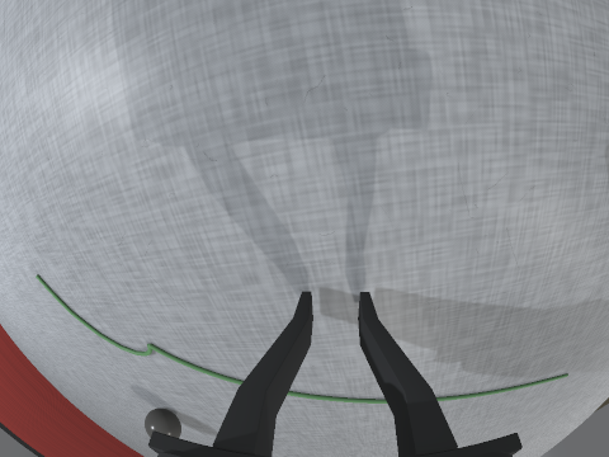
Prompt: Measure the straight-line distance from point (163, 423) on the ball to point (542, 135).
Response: 0.35 metres.

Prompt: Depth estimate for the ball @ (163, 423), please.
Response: 0.2 metres.

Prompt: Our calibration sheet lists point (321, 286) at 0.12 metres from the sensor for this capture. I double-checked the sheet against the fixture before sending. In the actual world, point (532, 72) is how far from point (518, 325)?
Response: 0.14 metres.

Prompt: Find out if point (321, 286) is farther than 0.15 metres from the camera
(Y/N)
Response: N.

